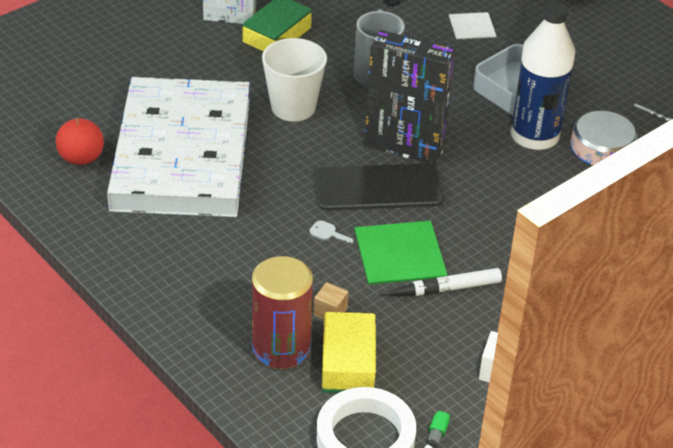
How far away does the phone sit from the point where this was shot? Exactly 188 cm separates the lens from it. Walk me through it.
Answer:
Depth = 188.0 cm (your figure)
There's nothing to calculate: the depth is 188.0 cm.
